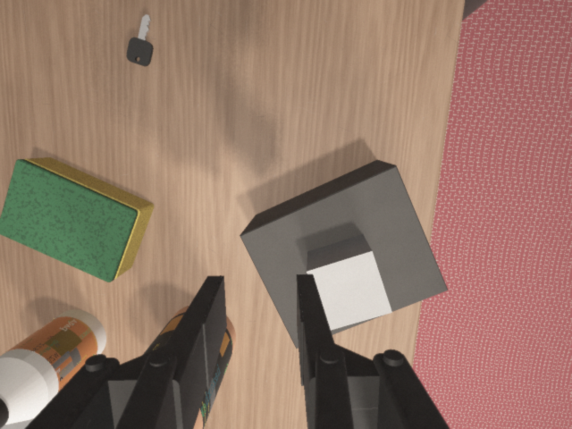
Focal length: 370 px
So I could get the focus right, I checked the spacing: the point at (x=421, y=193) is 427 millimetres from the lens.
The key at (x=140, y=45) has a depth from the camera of 413 millimetres.
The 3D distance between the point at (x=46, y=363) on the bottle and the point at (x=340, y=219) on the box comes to 346 millimetres.
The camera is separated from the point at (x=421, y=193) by 427 millimetres.
